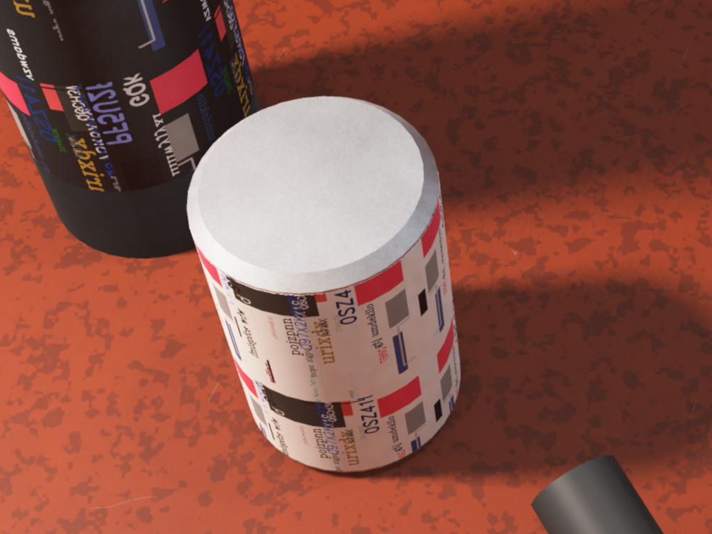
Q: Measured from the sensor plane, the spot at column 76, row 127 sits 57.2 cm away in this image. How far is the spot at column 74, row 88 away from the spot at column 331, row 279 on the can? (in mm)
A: 150 mm
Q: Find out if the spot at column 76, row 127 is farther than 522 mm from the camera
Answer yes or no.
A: Yes
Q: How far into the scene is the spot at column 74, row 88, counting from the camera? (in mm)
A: 554 mm
